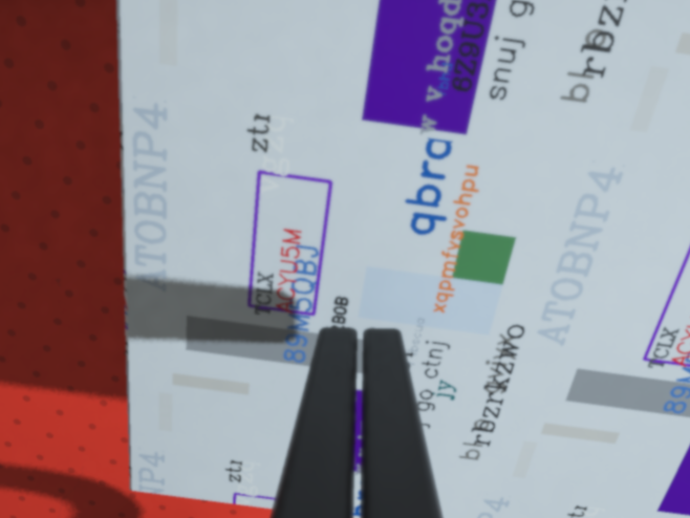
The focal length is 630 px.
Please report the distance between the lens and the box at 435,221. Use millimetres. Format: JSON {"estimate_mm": 109}
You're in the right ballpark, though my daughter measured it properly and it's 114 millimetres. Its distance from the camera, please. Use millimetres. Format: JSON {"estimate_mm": 114}
